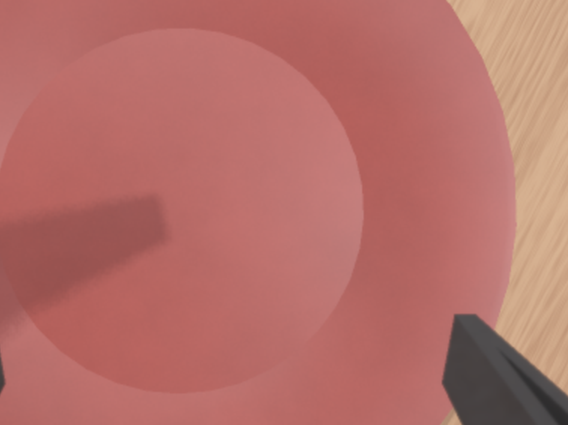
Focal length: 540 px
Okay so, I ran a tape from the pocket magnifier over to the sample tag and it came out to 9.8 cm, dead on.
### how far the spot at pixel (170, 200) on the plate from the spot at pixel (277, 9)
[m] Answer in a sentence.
The spot at pixel (170, 200) on the plate and the spot at pixel (277, 9) are 0.065 meters apart.

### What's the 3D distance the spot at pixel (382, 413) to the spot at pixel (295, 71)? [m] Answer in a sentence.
The spot at pixel (382, 413) and the spot at pixel (295, 71) are 0.106 meters apart.

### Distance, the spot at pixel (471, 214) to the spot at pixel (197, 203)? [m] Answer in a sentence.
Measured point to point, the spot at pixel (471, 214) and the spot at pixel (197, 203) are 0.082 meters apart.

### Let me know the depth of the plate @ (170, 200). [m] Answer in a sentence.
The range from the camera to the plate @ (170, 200) is 0.161 meters.

